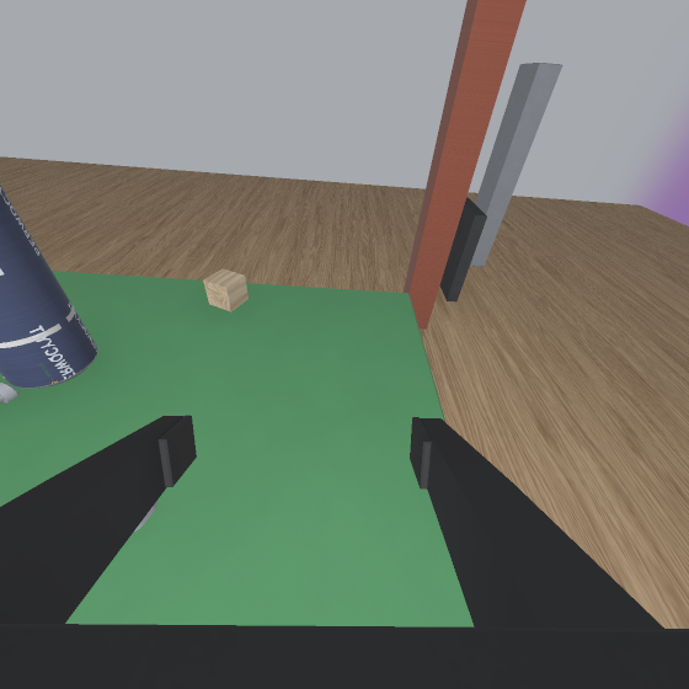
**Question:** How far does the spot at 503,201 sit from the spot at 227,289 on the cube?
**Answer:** Roughly 2461 millimetres.

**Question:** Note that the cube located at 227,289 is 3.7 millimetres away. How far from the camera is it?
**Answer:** That 3.7 millimetres doesn't fit this picture. I'd estimate 279 millimetres.

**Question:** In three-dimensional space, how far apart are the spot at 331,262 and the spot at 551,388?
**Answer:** About 1645 millimetres apart.

